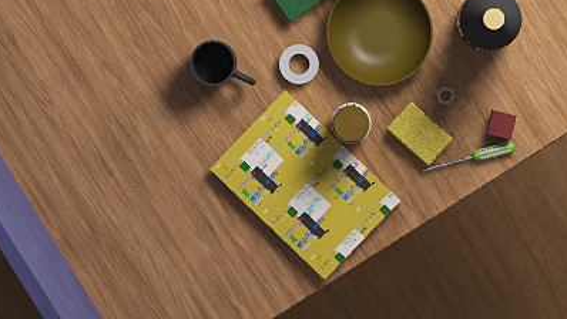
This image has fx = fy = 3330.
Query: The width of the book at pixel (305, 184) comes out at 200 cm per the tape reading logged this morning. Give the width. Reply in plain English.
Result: That 200 cm doesn't fit this picture. I'd estimate 16 cm.
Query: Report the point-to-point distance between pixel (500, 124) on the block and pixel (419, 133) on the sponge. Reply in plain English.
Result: Roughly 12 cm.
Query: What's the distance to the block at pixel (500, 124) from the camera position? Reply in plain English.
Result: It's roughly 503 cm from the lens.
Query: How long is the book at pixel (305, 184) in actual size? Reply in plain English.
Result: It's about 24 cm long.
